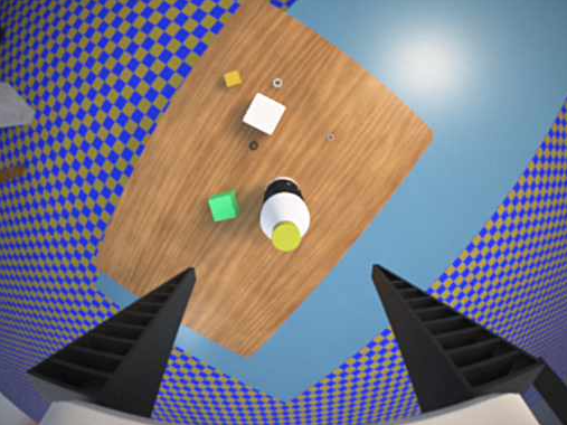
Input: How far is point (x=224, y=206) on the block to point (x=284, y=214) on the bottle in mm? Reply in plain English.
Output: Between point (x=224, y=206) on the block and point (x=284, y=214) on the bottle, the distance is 152 millimeters.
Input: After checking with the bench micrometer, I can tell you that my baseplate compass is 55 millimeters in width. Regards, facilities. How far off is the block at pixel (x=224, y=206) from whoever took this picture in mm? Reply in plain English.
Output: The range from the camera to the block at pixel (x=224, y=206) is 434 millimeters.
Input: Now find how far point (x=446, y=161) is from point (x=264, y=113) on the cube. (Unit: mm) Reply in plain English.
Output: The straight-line distance between point (x=264, y=113) on the cube and point (x=446, y=161) is 335 millimeters.
